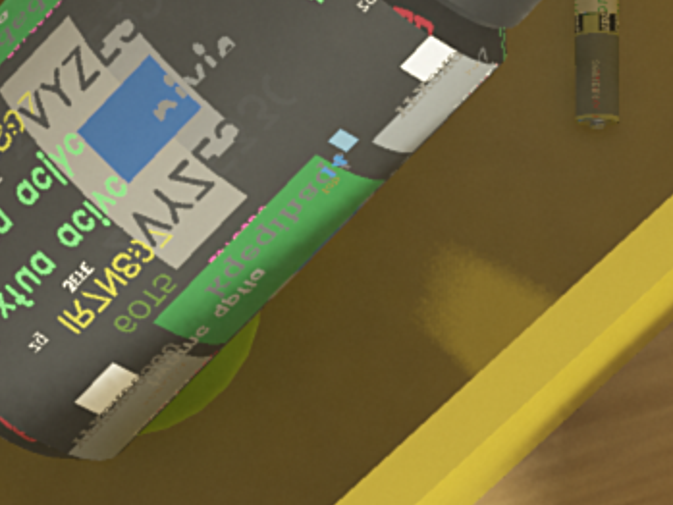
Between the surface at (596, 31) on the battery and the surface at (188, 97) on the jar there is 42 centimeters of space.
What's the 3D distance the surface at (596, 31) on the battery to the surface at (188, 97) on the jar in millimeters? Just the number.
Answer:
420
